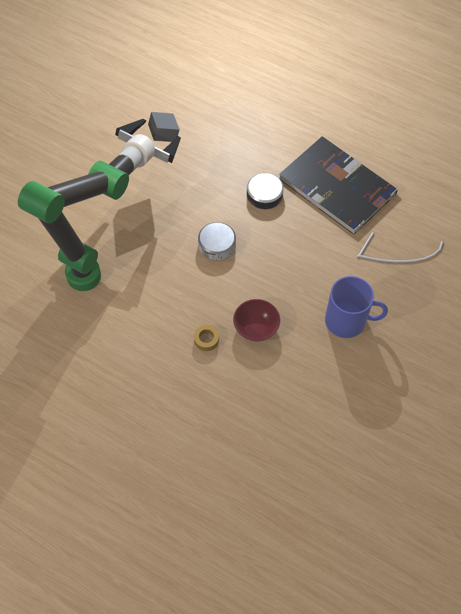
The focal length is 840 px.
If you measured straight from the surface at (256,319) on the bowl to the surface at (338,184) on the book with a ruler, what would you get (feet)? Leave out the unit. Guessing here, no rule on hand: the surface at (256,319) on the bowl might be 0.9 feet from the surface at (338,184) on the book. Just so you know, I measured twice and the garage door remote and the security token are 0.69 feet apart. 1.3
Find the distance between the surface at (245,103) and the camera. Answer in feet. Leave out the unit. 6.9
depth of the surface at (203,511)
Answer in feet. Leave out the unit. 5.3
